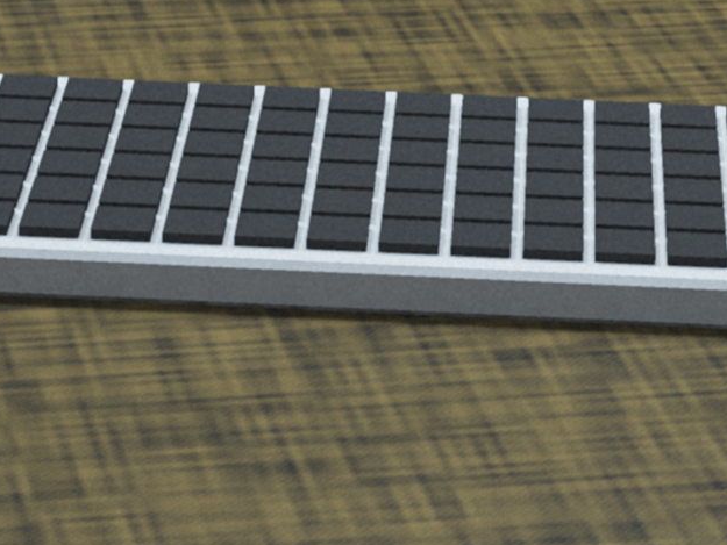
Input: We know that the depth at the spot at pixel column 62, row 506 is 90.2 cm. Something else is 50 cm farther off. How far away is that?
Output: Going by the figure you gave, it's 140.2 cm.
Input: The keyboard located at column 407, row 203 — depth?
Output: That's 102.9 cm.
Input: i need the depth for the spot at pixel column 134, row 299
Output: That's 100.6 cm.
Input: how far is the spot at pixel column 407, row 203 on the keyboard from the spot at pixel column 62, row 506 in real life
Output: Straight line: 16.6 cm.
